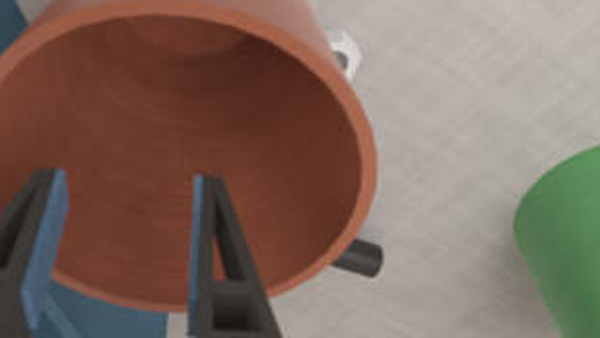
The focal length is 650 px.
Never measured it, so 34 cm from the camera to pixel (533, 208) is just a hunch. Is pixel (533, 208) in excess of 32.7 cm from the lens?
no

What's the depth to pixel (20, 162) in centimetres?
Pixel (20, 162) sits about 14.2 cm away.

